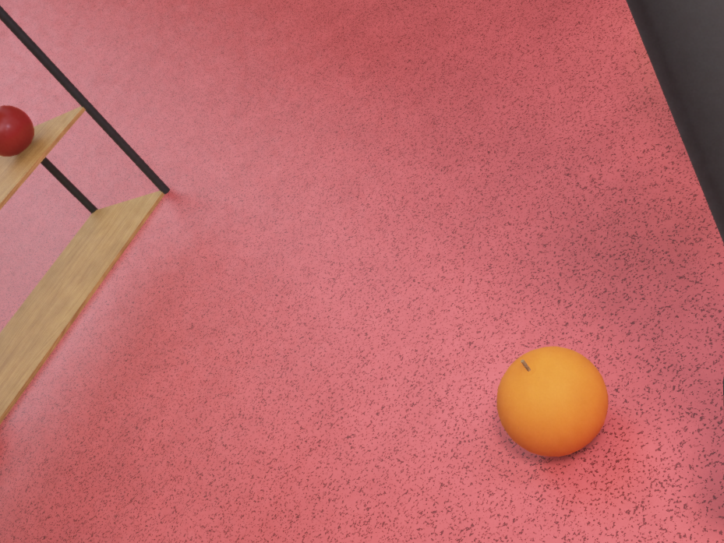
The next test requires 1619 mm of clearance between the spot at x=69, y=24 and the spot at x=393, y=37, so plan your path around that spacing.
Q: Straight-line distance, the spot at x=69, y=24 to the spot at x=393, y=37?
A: Approx. 2150 mm.
